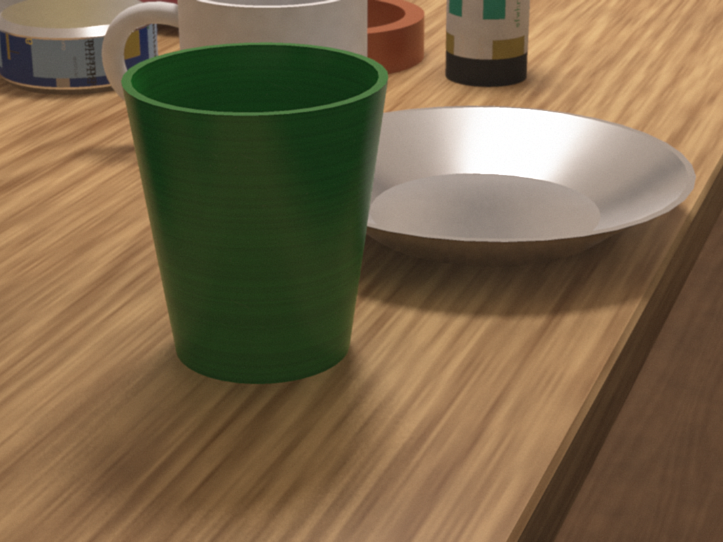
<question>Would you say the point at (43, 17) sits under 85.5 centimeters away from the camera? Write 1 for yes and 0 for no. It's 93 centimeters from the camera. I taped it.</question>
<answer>0</answer>
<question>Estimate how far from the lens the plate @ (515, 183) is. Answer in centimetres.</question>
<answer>76.5 centimeters</answer>
